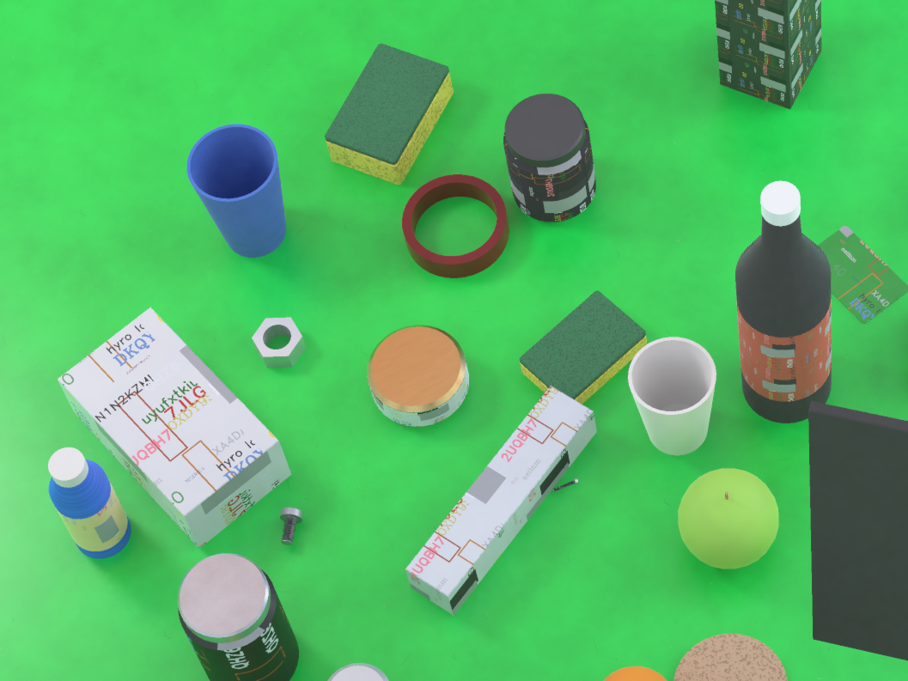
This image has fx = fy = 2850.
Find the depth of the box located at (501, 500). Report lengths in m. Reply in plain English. 2.36 m or so.
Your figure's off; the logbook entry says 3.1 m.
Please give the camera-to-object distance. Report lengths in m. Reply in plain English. 3.1 m, as you mentioned.
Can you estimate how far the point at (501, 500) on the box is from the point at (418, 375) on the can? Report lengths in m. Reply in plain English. 0.19 m
